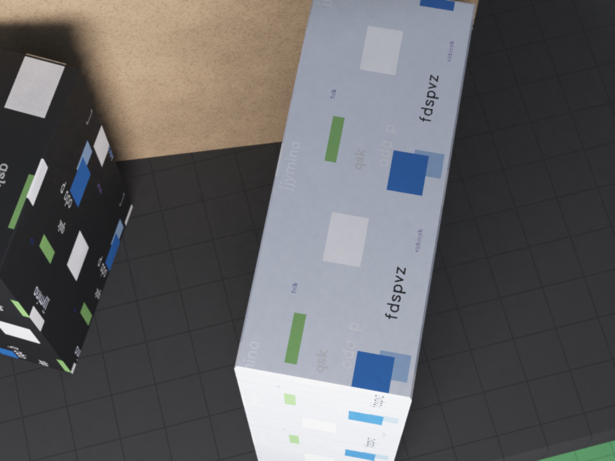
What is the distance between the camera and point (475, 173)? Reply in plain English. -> Point (475, 173) has a depth from the camera of 723 mm.
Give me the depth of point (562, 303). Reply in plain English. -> Point (562, 303) has a depth from the camera of 697 mm.
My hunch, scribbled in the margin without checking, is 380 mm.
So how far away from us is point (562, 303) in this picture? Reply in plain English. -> Measured from the camera, point (562, 303) is 697 mm away.
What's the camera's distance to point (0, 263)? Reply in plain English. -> Measured from the camera, point (0, 263) is 529 mm away.
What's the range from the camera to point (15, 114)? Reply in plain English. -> The camera is separated from point (15, 114) by 552 mm.
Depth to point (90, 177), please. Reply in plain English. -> The distance from the camera to point (90, 177) is 620 mm.
